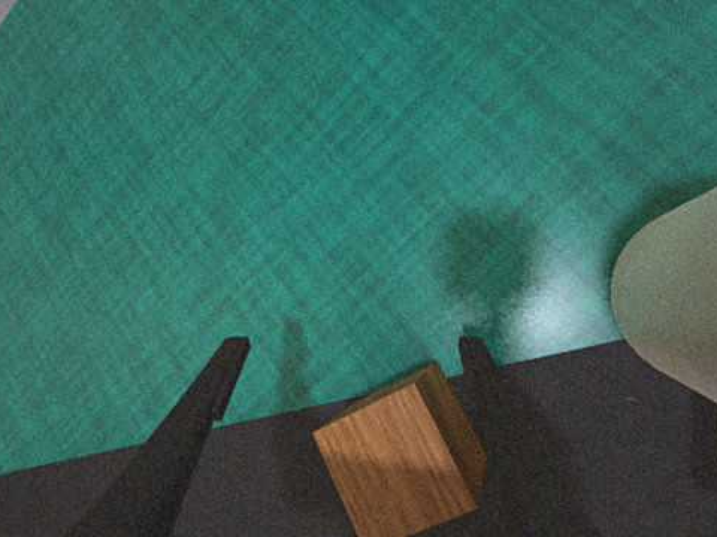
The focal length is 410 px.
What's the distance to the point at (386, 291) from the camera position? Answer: 18.8 centimetres
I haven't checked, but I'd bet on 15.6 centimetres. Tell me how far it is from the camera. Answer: 18.8 centimetres
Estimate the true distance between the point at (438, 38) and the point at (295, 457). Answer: 21 centimetres
